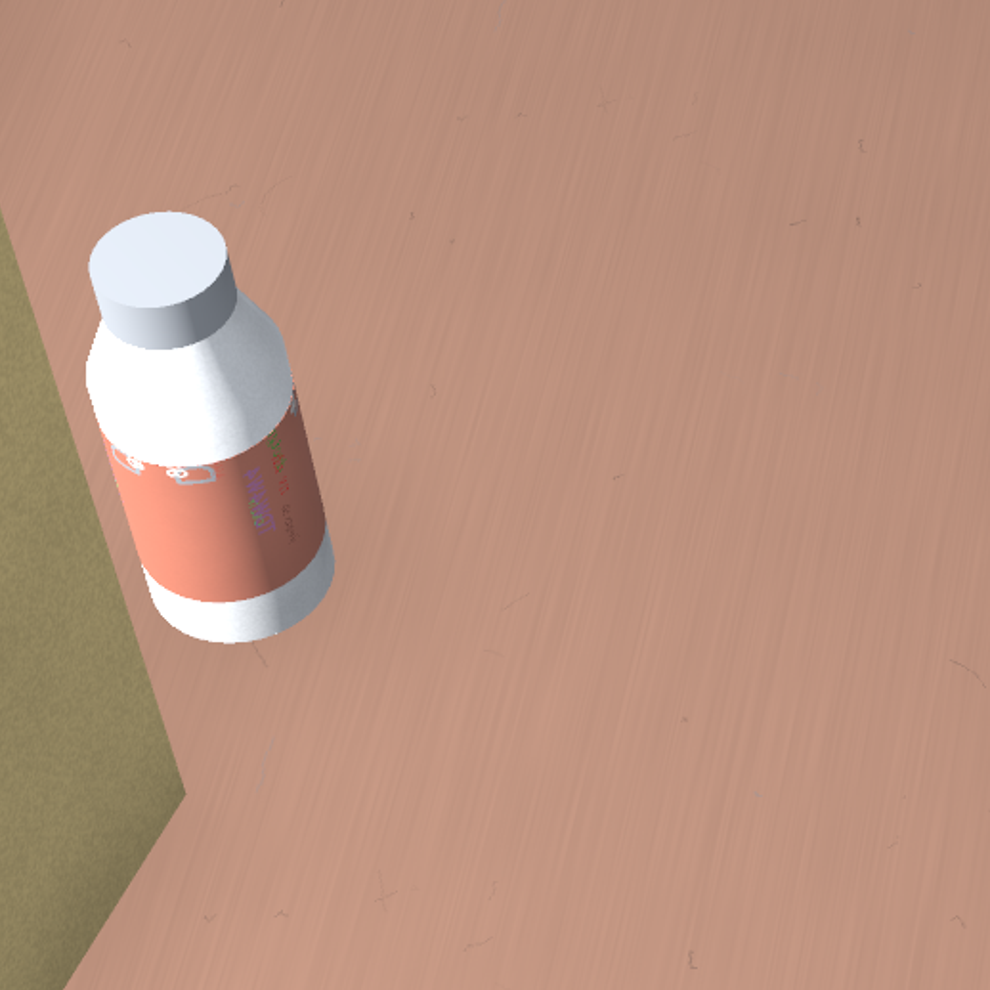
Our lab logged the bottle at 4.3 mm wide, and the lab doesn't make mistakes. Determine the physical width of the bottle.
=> That 4.3 mm doesn't fit this picture. I'd estimate 4.3 cm.
